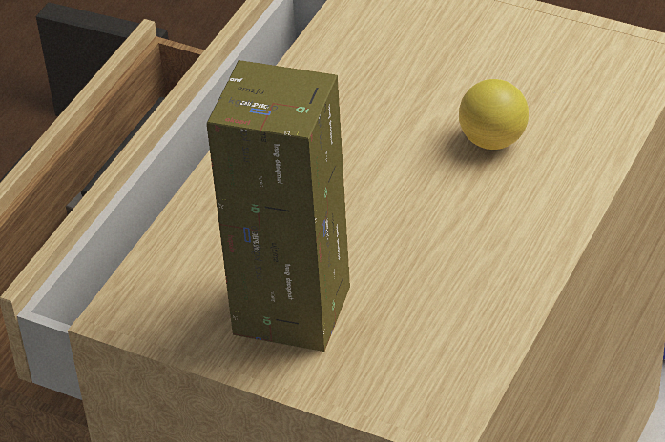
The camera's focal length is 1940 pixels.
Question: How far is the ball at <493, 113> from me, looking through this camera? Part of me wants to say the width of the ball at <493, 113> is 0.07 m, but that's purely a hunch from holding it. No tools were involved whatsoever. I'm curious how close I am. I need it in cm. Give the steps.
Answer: True size ≈ 5.5 cm
Endpoints: (459, 114), (528, 114)
Size in pixels = 528 - 459 = 69 px
Distance from the camera = focal length · true size / size in pixels = 1940 · 5.5 / 69 = 154.6 cm
